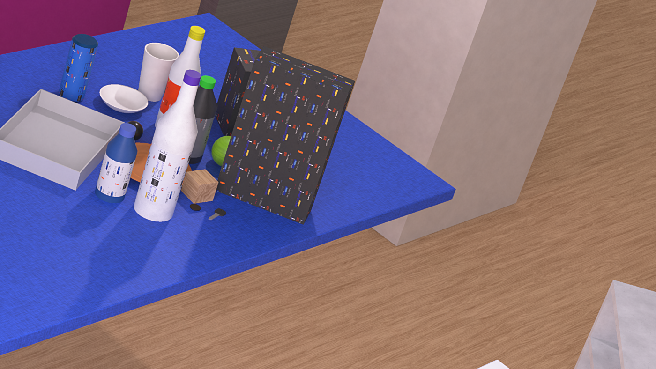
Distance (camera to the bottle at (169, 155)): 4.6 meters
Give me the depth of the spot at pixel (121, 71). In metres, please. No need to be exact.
5.3 meters.
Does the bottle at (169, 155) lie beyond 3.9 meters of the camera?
Yes.
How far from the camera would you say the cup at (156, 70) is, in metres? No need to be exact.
5.1 meters.
